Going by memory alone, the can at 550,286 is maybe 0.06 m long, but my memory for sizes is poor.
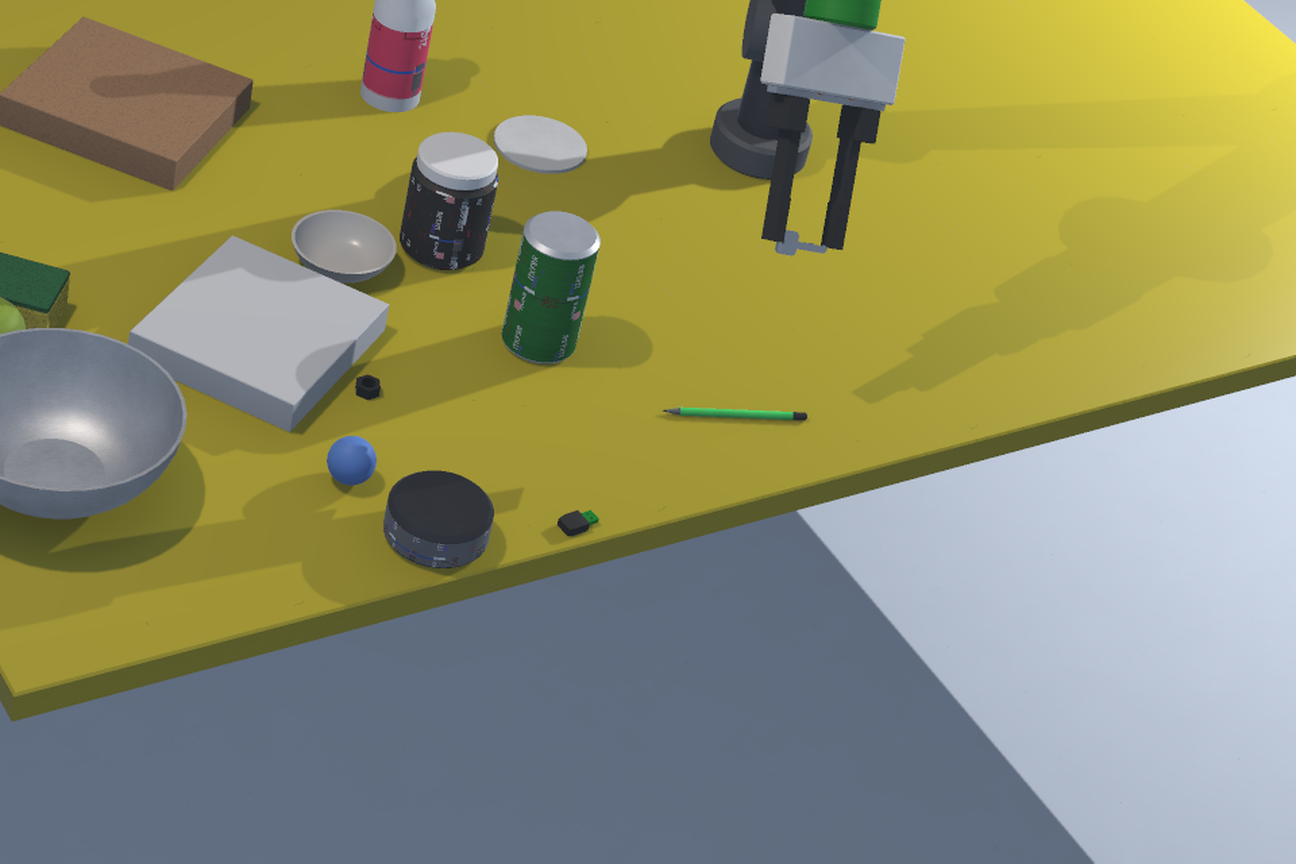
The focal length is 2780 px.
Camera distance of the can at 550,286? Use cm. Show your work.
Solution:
True size ≈ 13.2 cm
Endpoints: (532, 360), (567, 213)
Apparent size = √((567 − 532)² + (360 − 213)²) = 151 px
Depth = focal length × true size / apparent size = 2780 × 13.2 / 151 = 243.0 cm
